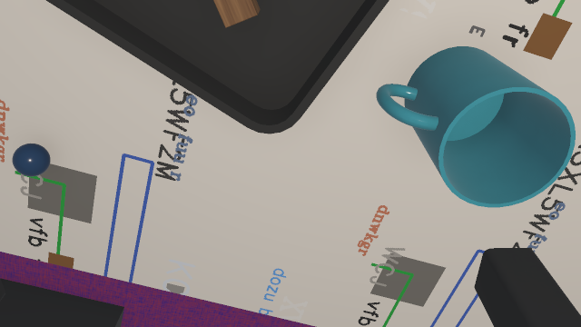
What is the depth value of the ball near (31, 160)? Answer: Around 40.4 centimeters.
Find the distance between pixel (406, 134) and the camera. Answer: Around 41.6 centimeters.
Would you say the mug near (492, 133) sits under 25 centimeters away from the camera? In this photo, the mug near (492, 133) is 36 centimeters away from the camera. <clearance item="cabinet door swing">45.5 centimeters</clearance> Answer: No.
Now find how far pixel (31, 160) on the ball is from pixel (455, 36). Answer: Around 34.8 centimeters.
